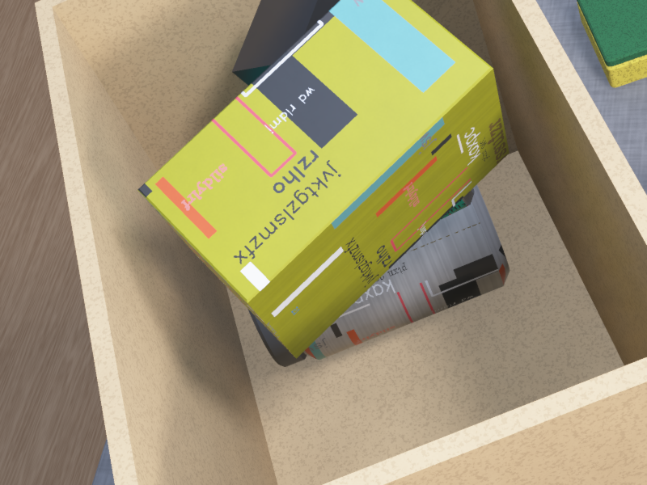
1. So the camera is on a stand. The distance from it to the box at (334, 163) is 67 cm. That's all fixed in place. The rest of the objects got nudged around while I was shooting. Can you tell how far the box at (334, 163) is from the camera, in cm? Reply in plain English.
The z-distance from the camera to the box at (334, 163) is 67 cm.
